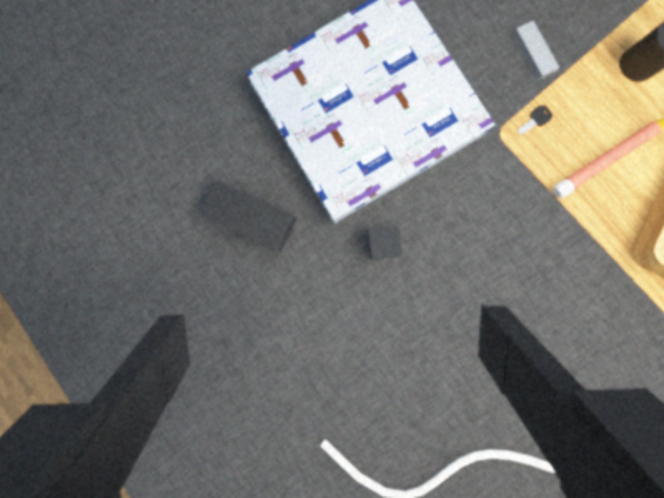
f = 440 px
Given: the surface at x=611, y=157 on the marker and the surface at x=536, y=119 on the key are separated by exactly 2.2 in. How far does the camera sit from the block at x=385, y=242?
11.7 in
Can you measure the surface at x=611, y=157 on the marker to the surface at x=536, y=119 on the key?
2.2 in
